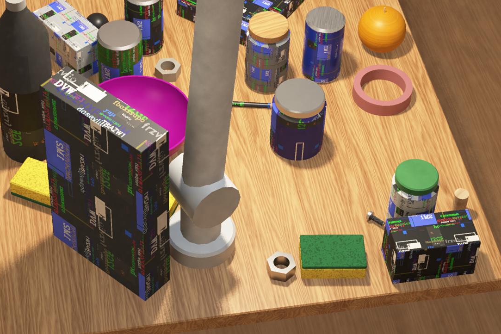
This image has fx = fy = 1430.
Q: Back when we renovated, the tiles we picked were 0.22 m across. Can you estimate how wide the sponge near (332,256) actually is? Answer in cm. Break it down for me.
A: Depth ≈ 214.0 cm
Edges: (332, 234), (332, 278)
Size in pixels = 278 - 234 = 44 px
Actual size = depth × size in pixels / focal length = 214.0 × 44 / 1430 = 6.6 cm
